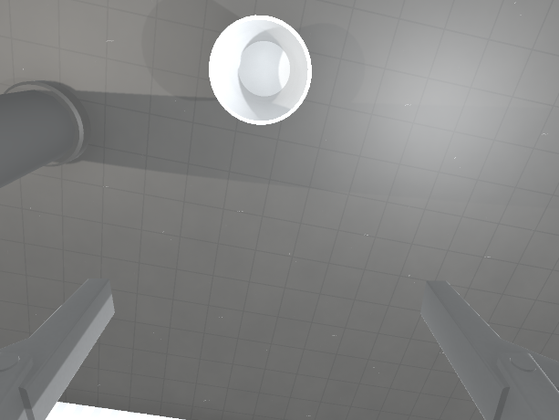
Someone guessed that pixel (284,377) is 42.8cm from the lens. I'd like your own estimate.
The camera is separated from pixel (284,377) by 55.6cm.
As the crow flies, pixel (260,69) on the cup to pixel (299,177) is 12.6cm.
